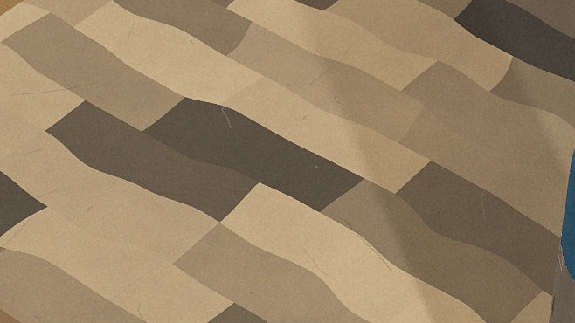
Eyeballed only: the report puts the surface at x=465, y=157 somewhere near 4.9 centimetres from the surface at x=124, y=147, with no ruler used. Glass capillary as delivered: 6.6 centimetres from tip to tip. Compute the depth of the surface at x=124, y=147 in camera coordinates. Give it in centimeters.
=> Relative to the camera, the surface at x=124, y=147 sits at a depth of 57.8 cm.
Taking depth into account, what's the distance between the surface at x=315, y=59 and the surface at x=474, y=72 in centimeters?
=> The segment joining the surface at x=315, y=59 and the surface at x=474, y=72 has a length of 5.9 cm.
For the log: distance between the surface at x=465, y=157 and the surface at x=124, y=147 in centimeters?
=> Measured in 3D, the distance from the surface at x=465, y=157 to the surface at x=124, y=147 is 11.9 cm.
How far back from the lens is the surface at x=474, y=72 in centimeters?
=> Measured from the camera, the surface at x=474, y=72 is 60.3 cm away.
